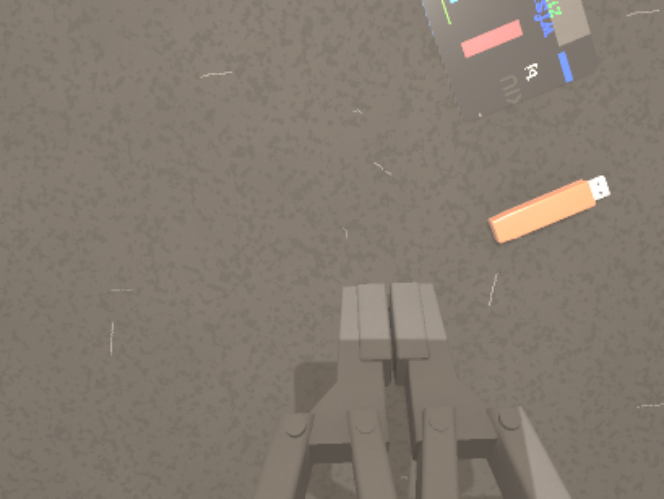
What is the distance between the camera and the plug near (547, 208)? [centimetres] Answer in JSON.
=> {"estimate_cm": 18.7}
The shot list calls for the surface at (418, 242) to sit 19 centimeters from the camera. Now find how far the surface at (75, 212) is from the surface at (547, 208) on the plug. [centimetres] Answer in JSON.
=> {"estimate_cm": 18.5}
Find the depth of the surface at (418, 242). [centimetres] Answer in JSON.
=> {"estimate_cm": 19.8}
